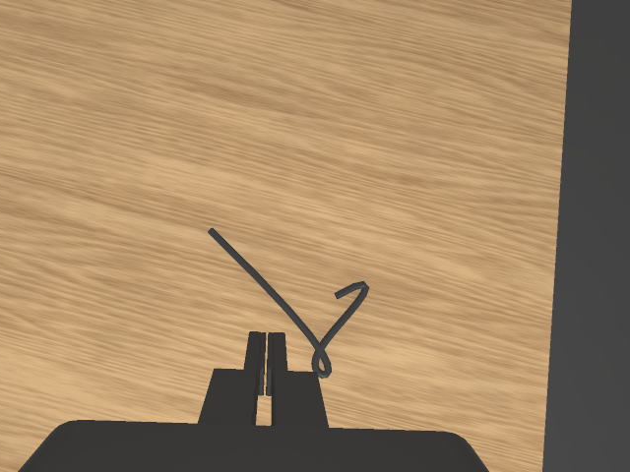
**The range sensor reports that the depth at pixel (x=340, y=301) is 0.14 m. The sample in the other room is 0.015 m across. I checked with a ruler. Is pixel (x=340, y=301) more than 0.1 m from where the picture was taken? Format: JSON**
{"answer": true}

